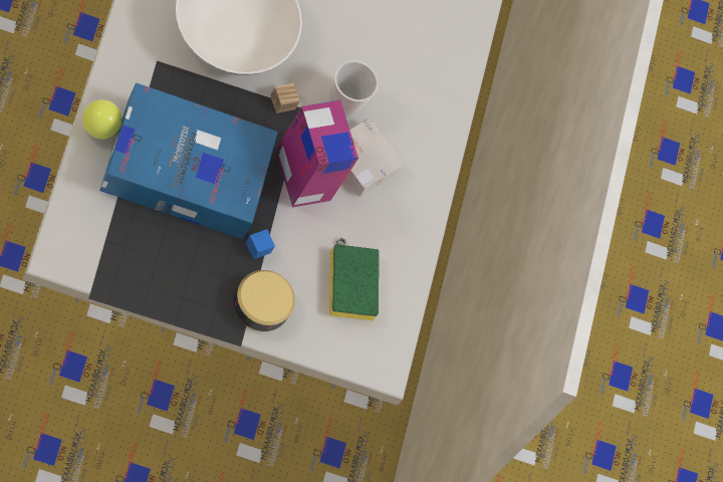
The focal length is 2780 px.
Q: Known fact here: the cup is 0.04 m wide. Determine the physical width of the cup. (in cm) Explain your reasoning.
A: True span: about 4.0 cm, as given
Answer: 4.0 cm
